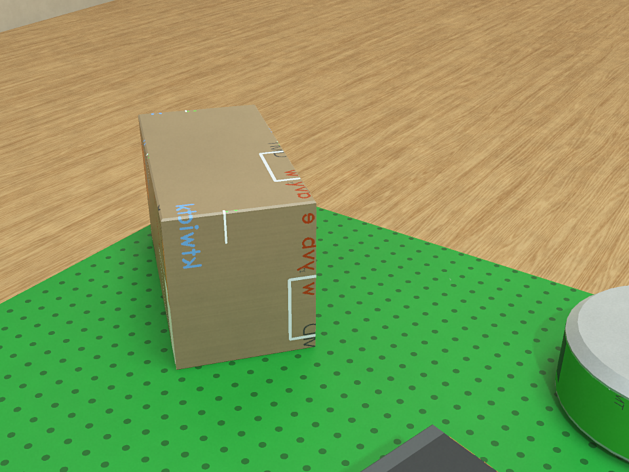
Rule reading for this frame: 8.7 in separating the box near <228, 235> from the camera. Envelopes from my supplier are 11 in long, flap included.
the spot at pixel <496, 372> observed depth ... 9.4 in
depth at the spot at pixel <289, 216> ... 8.8 in
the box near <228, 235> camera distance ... 8.7 in
